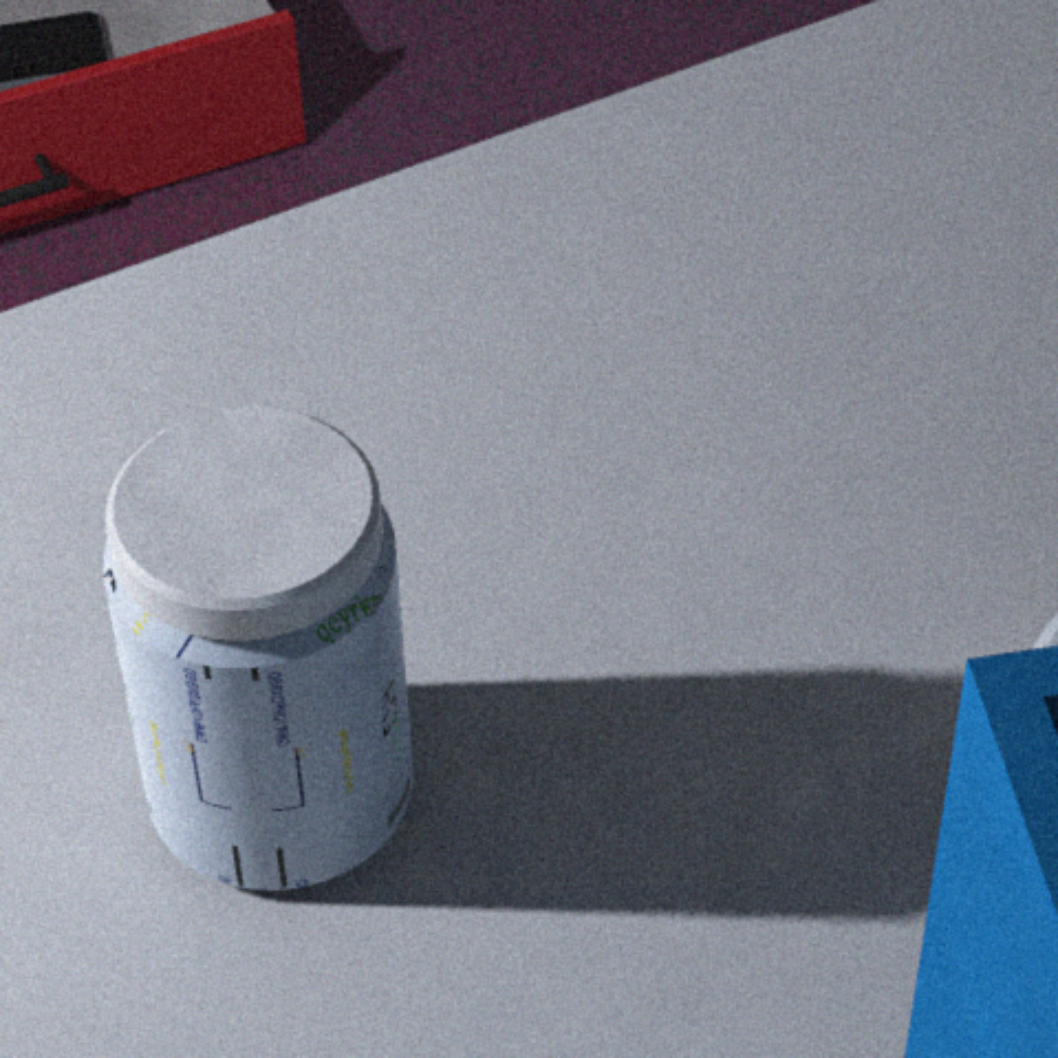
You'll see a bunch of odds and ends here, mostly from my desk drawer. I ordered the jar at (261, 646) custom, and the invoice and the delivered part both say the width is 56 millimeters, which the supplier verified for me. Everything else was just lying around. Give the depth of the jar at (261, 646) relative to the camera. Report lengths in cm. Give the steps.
True size = 5.6 cm (given)
Endpoints: (119, 659), (402, 638)
Size in pixels = √((402 - 119)² + (659 - 638)²) = 284 px
Focal length ≈ 2870 px
Depth = focal length · true size / size in pixels = 2870 · 5.6 / 284 = 56.6 cm
